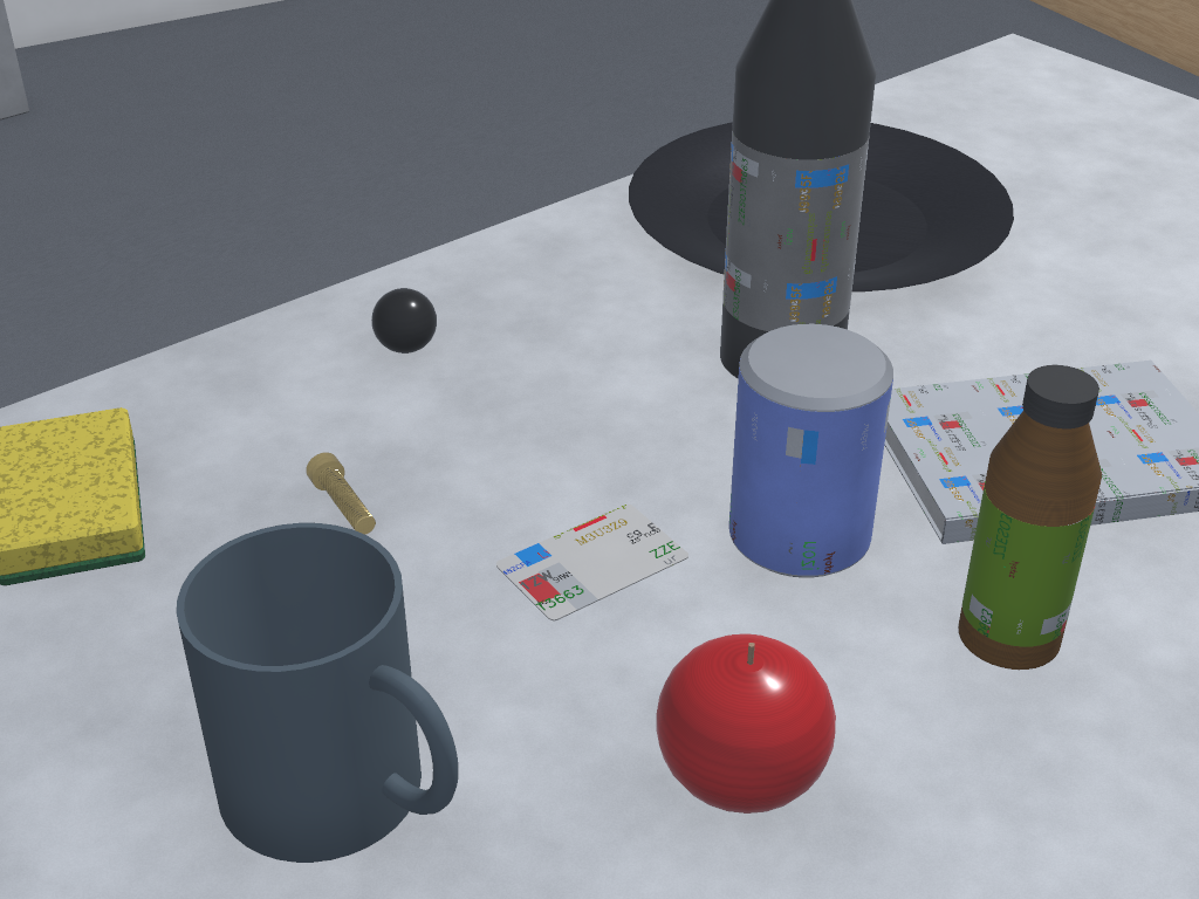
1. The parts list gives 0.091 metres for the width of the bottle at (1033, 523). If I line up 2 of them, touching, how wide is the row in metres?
0.182 m
